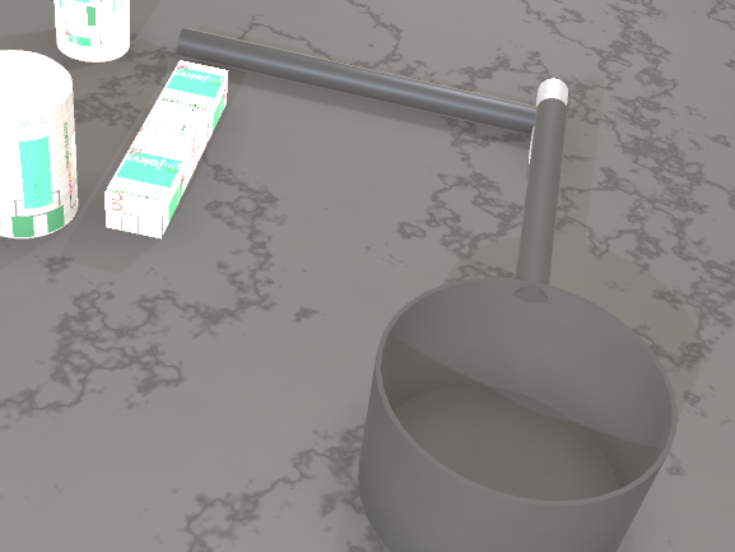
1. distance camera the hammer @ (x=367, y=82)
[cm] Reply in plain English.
About 97.2 centimetres from the camera.
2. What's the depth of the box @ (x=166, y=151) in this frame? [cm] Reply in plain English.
Around 84.1 centimetres.
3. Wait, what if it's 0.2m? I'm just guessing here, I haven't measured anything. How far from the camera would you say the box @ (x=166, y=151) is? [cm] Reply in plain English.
84.1 centimetres from the camera.
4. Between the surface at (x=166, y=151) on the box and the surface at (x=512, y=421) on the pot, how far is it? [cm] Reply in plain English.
Just about 32.4 centimetres.
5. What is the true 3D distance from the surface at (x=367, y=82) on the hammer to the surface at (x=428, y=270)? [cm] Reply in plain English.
I get 21.8 centimetres.
